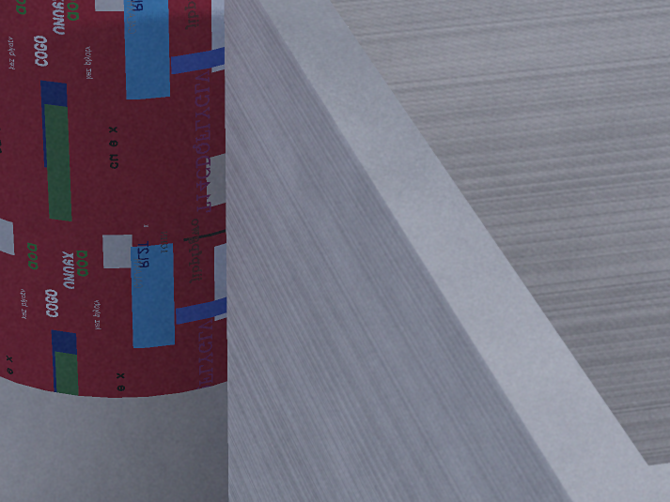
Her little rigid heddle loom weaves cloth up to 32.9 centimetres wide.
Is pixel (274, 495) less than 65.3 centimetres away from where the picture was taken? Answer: Yes
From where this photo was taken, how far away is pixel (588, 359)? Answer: 54.9 centimetres
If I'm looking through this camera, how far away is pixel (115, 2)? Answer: 56.6 centimetres
